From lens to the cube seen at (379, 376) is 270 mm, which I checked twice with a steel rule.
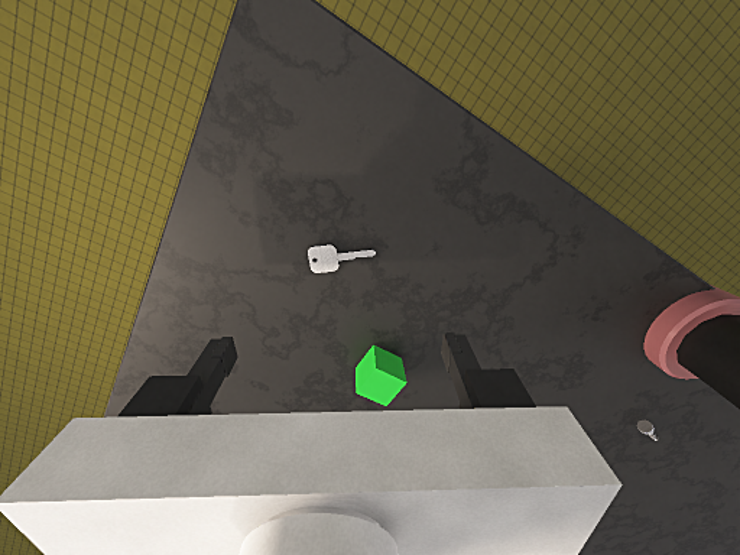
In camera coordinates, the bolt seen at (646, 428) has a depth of 349 mm.
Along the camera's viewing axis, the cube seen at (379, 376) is 270 mm out.
